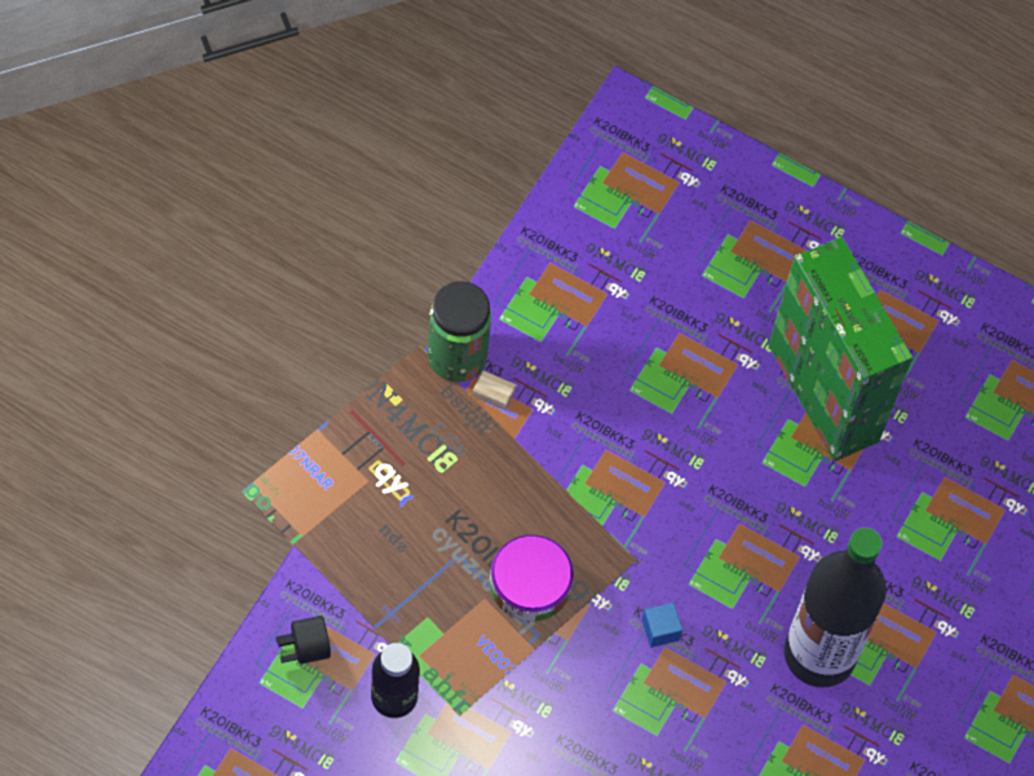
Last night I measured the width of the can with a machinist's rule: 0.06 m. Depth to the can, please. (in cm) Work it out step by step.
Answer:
Physical size = 6.0 cm (from the question)
Edge pixels: (491, 572), (571, 583)
Apparent size = sqrt((571 - 491)^2 + (583 - 572)^2) = 81 px
Focal length ≈ 3140 px
Distance = focal length * physical size / apparent size = 3140 * 6.0 / 81 = 232.6 cm
